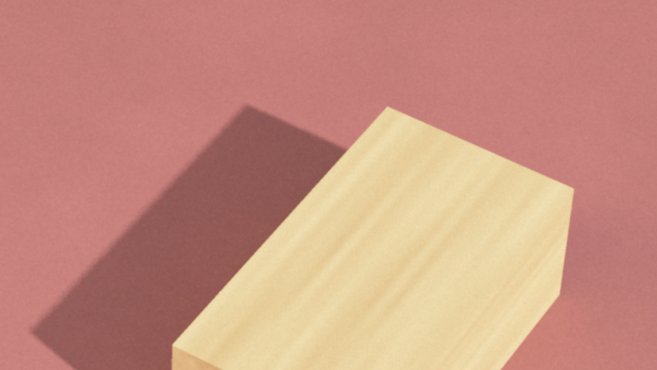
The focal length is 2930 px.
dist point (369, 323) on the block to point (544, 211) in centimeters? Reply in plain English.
~3.9 cm
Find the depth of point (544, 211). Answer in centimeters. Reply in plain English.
Depth: 47.7 cm.
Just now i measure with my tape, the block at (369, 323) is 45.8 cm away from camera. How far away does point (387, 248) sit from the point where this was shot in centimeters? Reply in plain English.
The depth is 47 cm.
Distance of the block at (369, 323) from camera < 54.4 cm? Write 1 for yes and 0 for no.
1
